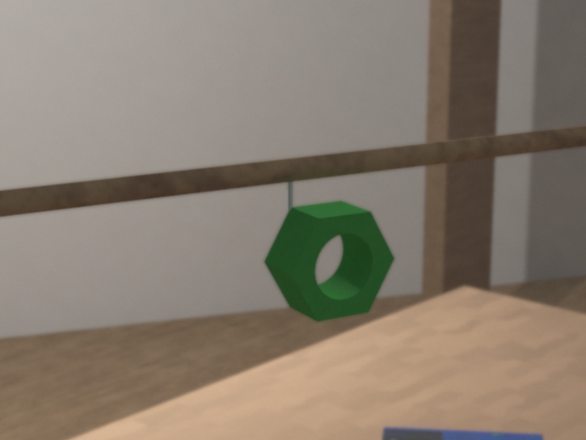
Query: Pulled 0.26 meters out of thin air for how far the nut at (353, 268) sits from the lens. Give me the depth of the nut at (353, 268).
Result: 0.413 meters
